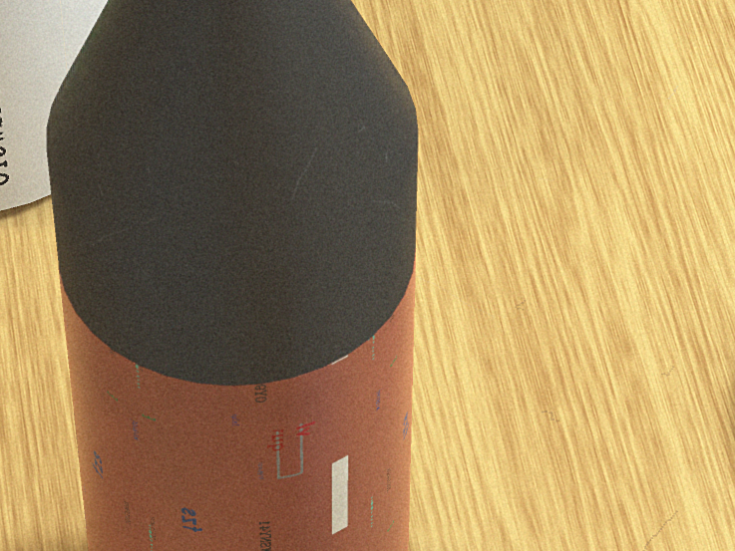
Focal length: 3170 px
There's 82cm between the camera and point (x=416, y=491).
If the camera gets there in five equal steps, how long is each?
It works out to 16.4cm.
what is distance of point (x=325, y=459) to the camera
It's 67.8cm away.
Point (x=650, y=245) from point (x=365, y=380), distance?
Straight line: 22.4cm.
